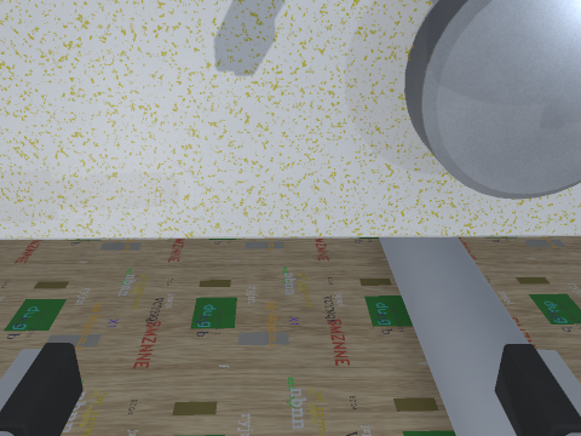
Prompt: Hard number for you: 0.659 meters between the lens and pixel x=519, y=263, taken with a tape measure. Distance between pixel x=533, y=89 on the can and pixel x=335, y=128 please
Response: Approx. 0.068 meters.

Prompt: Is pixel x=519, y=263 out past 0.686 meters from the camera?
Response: No.

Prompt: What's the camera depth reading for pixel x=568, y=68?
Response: Approx. 0.16 meters.

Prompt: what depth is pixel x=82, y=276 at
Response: Approx. 0.618 meters.

